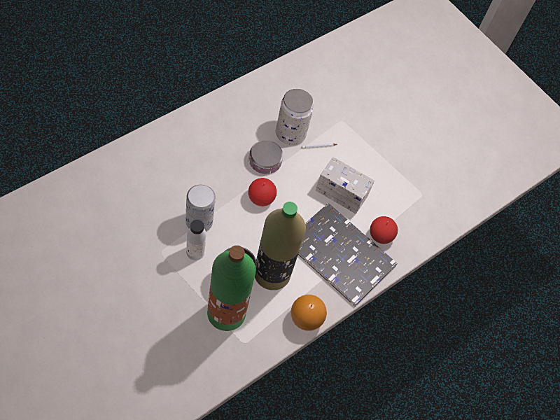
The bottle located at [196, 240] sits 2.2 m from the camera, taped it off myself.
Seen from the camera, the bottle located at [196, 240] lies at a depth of 2.2 m.
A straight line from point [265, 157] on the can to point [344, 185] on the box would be 0.28 m long.
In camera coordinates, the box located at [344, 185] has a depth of 2.39 m.
